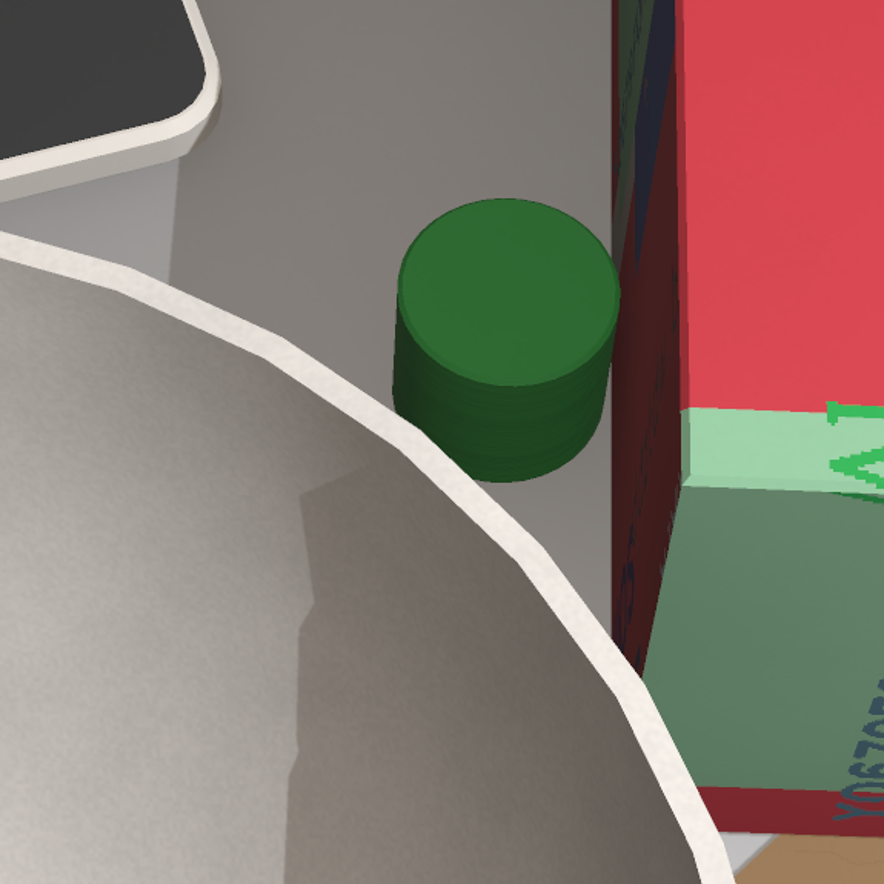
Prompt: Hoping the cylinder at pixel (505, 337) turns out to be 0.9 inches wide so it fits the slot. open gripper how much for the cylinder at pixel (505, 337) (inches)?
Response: Around 1 inch, I'd say.

